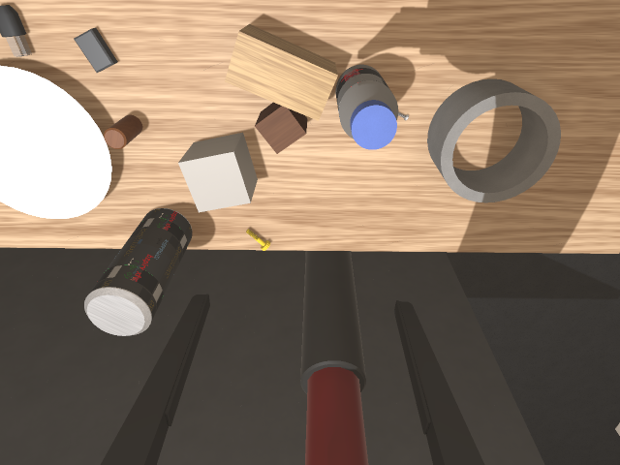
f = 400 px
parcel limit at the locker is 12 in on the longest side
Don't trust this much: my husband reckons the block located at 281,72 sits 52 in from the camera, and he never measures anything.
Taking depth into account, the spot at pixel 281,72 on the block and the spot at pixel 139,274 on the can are 8 in apart.
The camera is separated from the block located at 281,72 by 12 in.
